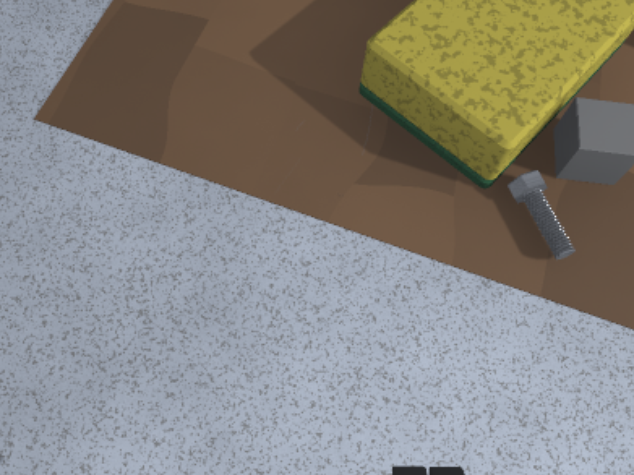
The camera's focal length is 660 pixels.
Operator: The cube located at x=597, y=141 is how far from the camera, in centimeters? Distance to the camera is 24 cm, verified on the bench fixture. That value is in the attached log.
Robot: 24 cm
